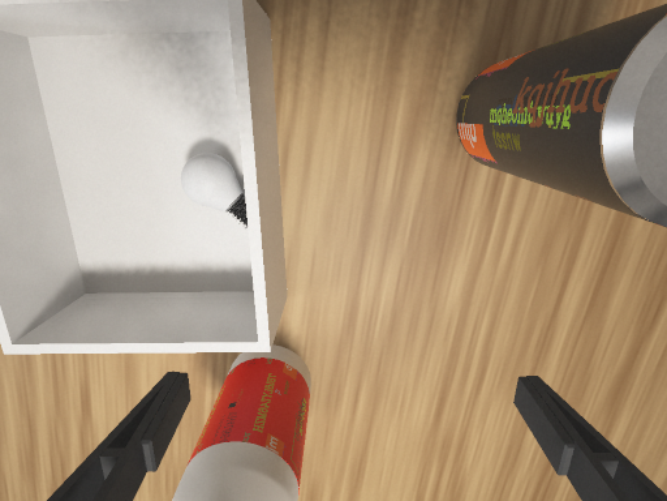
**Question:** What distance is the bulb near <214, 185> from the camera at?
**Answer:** 20 cm

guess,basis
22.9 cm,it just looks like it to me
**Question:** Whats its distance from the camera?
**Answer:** 20 cm

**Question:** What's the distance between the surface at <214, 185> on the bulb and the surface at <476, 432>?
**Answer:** 23.2 cm

